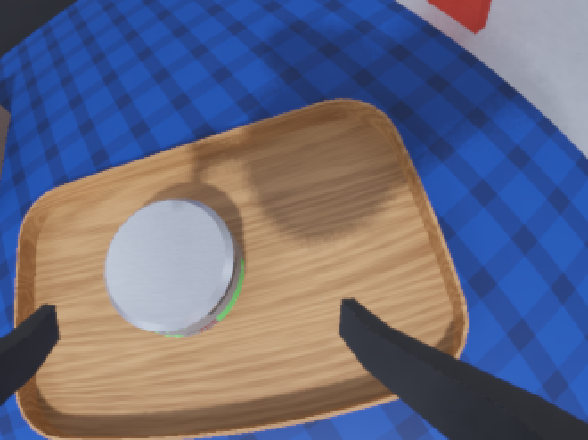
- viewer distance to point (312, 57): 31.7 centimetres
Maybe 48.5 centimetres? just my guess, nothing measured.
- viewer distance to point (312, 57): 31.7 centimetres
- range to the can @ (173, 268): 22.3 centimetres
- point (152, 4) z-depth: 38.3 centimetres
